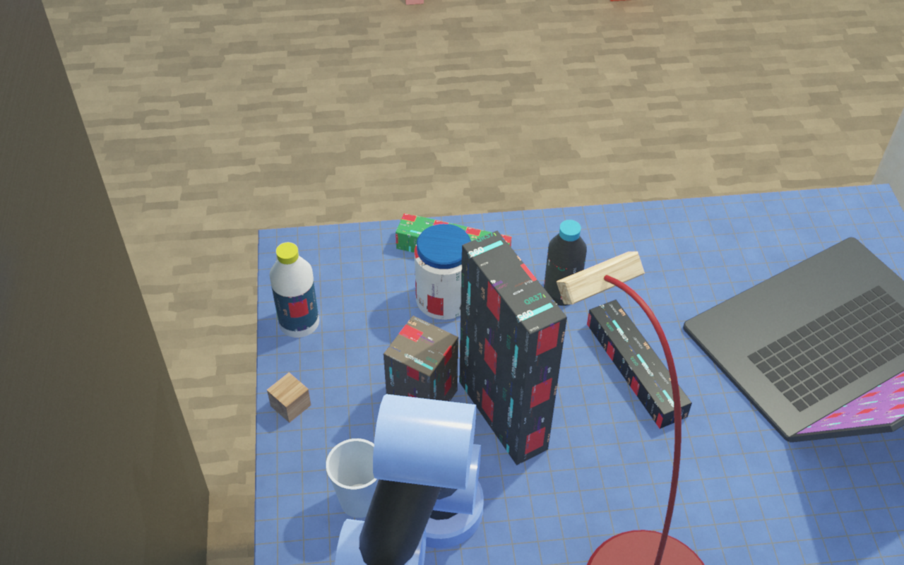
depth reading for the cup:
1.4 metres
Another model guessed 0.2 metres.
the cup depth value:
1.4 metres
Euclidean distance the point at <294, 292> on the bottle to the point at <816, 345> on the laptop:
0.8 metres
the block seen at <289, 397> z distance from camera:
1.5 metres
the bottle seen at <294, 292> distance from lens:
1.5 metres
